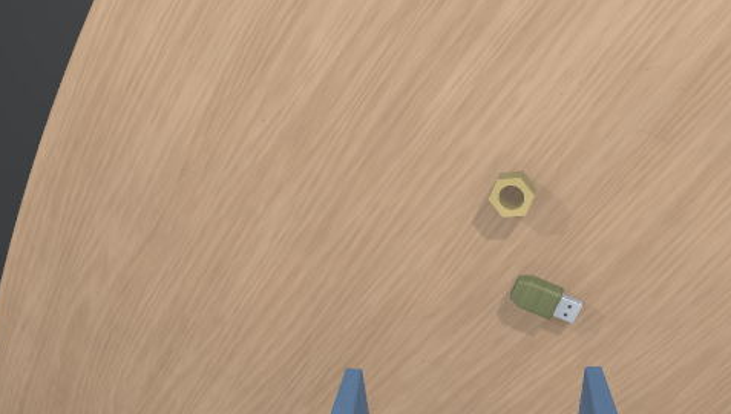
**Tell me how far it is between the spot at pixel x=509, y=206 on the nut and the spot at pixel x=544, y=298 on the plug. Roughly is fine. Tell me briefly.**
Around 5 centimeters.

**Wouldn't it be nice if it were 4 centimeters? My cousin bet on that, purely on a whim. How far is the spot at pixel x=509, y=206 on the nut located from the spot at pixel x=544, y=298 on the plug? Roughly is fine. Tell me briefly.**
Just about 5 centimeters.

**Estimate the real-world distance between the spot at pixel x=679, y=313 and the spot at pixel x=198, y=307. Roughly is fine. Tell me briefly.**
~29 centimeters

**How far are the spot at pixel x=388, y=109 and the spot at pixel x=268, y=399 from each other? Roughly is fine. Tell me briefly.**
approx 22 centimeters

